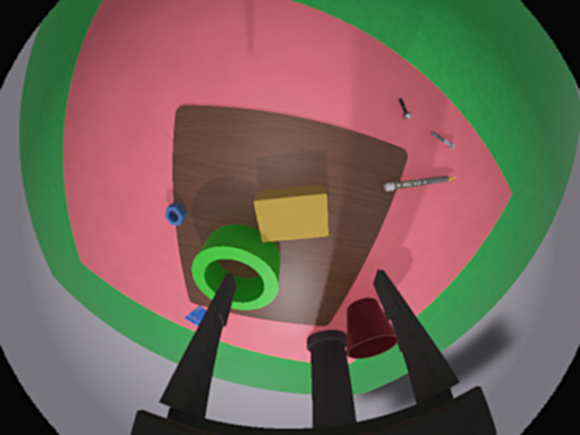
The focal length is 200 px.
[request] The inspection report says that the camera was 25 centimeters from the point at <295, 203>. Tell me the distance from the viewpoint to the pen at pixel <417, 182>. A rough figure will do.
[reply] About 26 centimeters
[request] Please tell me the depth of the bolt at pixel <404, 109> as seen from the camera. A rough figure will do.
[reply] About 21 centimeters
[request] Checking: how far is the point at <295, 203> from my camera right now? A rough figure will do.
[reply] 25 centimeters
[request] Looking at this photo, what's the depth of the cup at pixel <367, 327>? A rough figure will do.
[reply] About 31 centimeters
